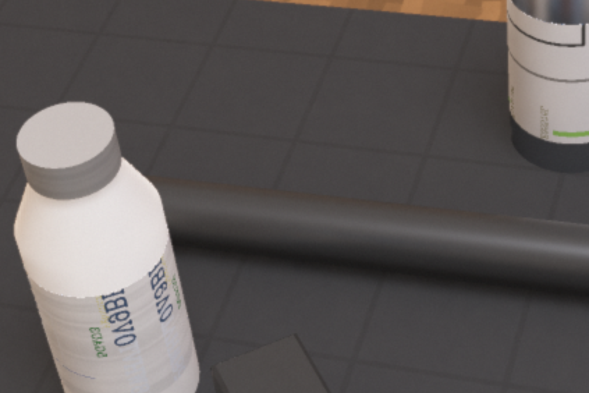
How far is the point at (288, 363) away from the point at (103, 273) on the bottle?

6.6cm

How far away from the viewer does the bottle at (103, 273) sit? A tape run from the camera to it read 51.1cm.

51.1cm

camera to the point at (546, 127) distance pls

62cm

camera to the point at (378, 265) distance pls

59.3cm

